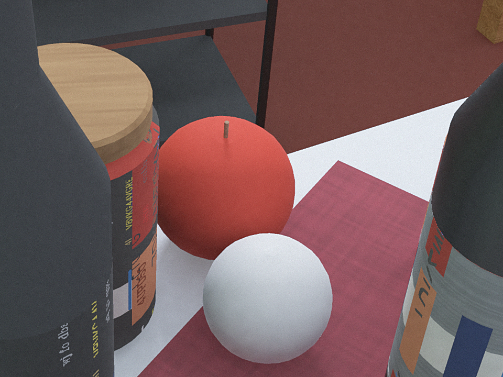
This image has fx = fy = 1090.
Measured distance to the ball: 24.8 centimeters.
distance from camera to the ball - 24.8 centimeters
